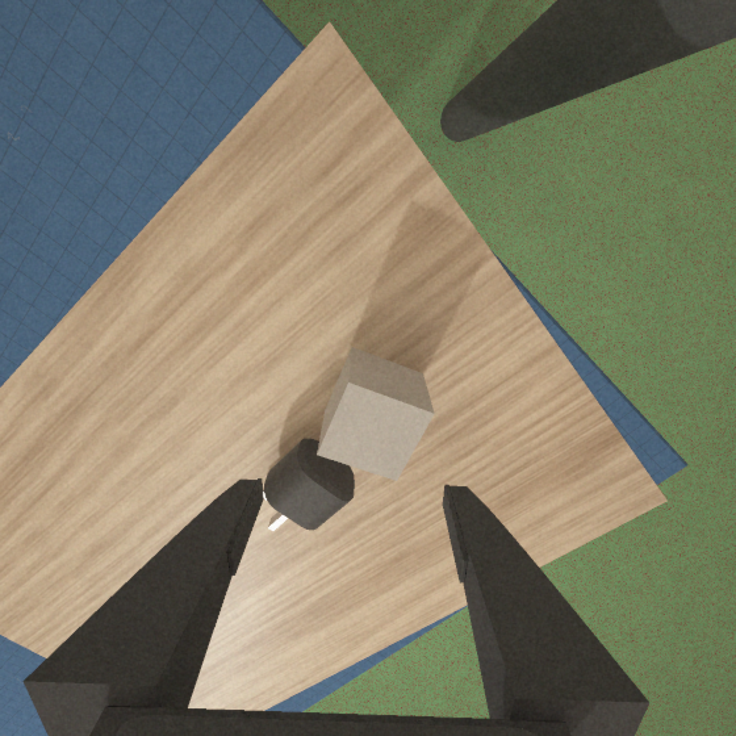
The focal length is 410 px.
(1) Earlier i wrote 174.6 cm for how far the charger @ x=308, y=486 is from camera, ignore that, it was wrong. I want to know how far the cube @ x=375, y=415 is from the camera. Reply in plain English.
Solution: The camera is separated from the cube @ x=375, y=415 by 19.9 cm.
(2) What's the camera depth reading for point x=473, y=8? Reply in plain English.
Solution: Point x=473, y=8 is at a depth of 85.2 cm.
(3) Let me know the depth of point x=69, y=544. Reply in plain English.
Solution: In camera coordinates, point x=69, y=544 has a depth of 29.7 cm.
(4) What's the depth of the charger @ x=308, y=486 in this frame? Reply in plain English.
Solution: The distance between the lens and the charger @ x=308, y=486 is 23 cm.
